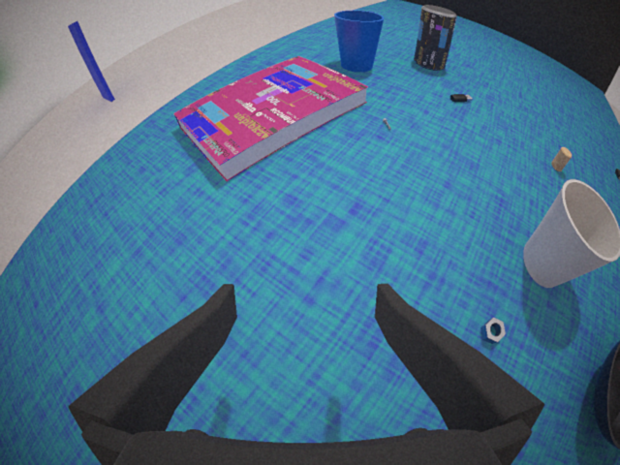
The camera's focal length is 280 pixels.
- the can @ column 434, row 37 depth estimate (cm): 37.8
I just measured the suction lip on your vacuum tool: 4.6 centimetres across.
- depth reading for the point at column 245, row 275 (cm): 24.4
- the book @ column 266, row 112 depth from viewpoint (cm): 32.5
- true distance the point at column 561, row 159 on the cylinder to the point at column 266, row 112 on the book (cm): 42.5
